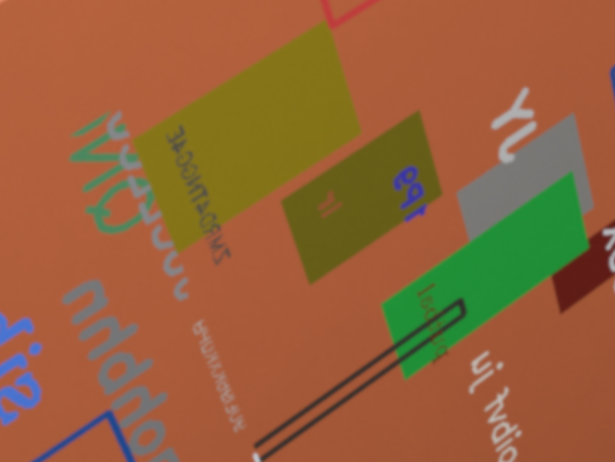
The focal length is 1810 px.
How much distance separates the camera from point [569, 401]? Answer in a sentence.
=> The depth is 9.3 inches.
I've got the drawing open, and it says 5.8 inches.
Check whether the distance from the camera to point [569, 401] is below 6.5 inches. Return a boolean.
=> True
